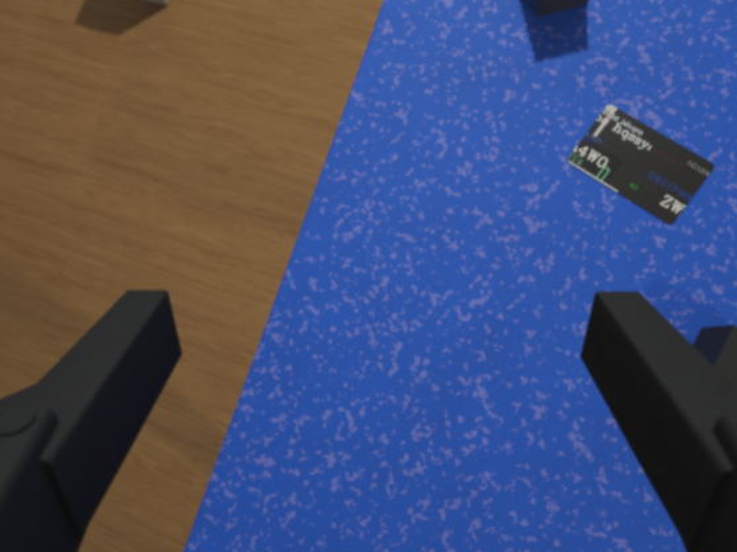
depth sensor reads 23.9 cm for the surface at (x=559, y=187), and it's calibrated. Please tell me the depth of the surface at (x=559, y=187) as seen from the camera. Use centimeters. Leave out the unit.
23.9
